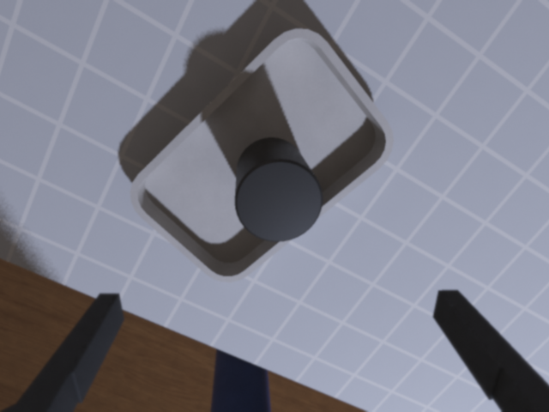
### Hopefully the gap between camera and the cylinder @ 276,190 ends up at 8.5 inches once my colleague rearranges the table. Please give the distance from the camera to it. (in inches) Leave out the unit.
7.8

